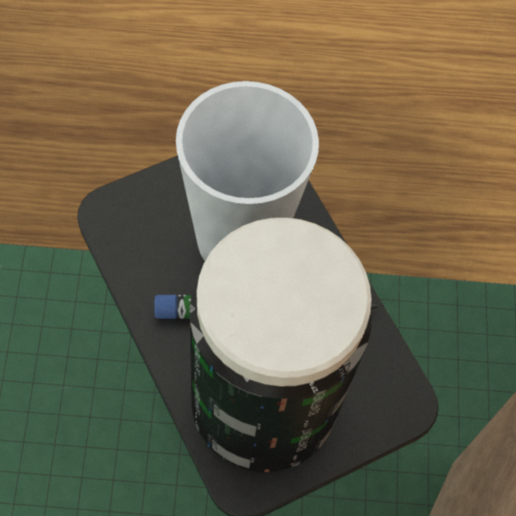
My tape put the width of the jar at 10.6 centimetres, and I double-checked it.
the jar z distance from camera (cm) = 59.6
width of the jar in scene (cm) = 10.6
